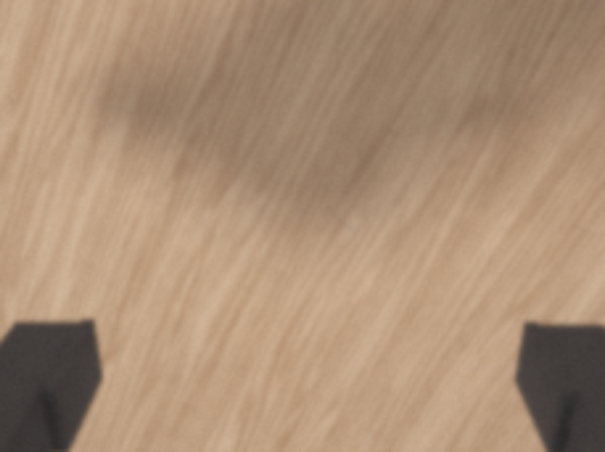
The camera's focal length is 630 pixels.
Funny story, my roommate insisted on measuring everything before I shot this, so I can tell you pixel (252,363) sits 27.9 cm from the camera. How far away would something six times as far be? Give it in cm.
167.4 cm.
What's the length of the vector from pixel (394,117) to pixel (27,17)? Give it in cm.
About 13.3 cm.
